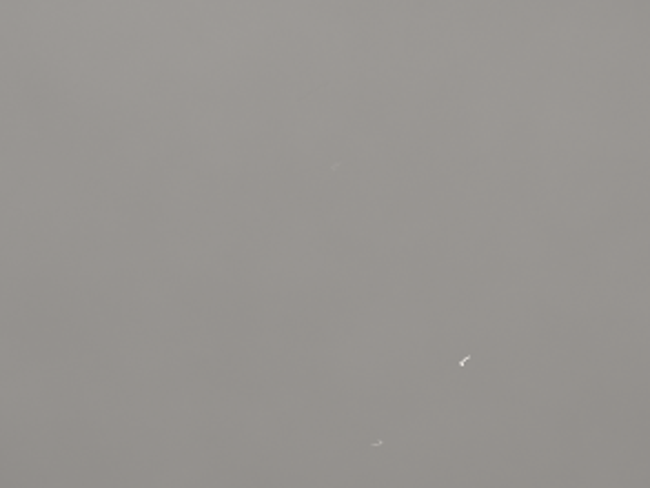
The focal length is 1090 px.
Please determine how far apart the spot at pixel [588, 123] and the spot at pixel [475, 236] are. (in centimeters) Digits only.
3.7

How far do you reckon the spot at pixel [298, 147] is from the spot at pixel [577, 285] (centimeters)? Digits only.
7.3

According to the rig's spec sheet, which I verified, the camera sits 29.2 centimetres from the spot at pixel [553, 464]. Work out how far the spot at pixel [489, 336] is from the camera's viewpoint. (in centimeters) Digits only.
28

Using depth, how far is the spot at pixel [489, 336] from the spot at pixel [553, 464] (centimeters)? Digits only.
4.3

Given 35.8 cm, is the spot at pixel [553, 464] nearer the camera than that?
yes

